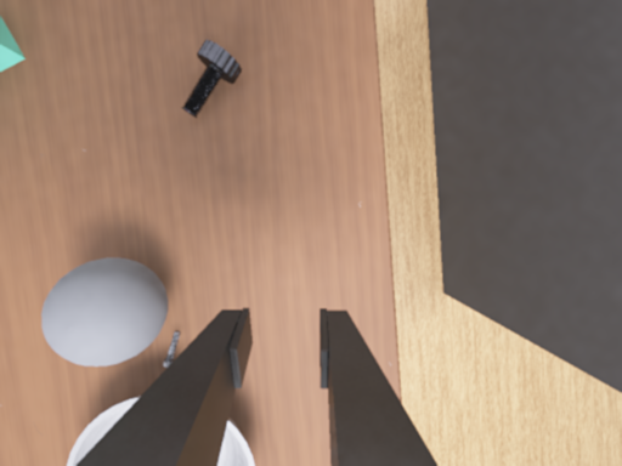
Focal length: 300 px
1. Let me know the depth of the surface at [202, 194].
7.5 inches.
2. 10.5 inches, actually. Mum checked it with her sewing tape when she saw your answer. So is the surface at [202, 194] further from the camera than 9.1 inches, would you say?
Yes
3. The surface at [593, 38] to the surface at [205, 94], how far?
It comes to 28.3 inches.
